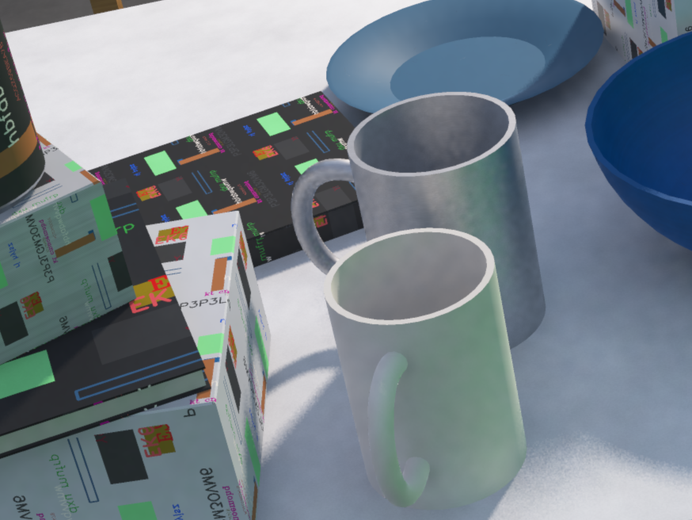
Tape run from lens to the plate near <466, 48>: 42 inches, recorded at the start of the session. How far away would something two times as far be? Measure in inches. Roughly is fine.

84 inches.

